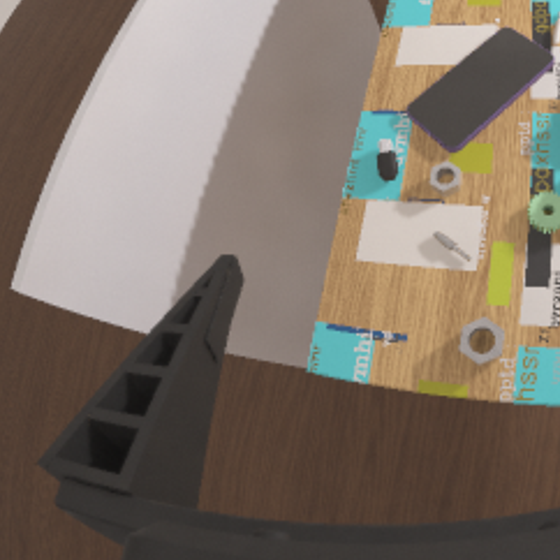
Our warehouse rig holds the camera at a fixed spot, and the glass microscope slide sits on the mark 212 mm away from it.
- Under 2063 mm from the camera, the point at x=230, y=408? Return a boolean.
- true
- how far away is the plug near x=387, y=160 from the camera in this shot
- around 396 mm
